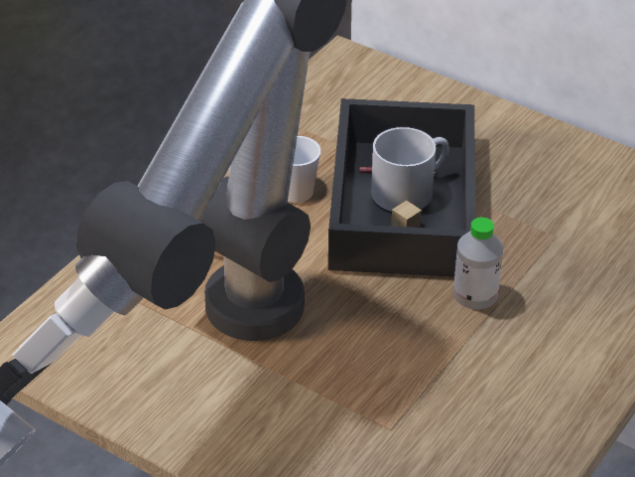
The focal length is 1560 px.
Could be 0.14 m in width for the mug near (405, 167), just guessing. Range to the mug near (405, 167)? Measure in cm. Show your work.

True size ≈ 9.4 cm
Endpoints: (372, 159), (433, 180)
Size in pixels = √((433 − 372)² + (180 − 159)²) = 65 px
Depth = focal length × true size ÷ size in pixels = 1560 × 9.4 ÷ 65 = 225.6 cm
